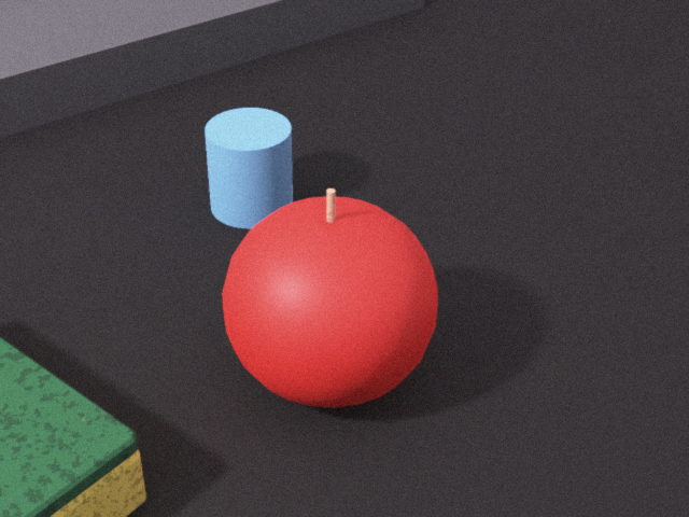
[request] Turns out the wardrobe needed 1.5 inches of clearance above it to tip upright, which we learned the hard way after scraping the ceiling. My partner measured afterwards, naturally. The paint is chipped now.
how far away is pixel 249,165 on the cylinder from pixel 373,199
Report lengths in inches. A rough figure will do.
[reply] 2
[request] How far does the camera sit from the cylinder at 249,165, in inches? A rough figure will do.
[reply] 15
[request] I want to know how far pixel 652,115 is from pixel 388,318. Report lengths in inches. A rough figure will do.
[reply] 10
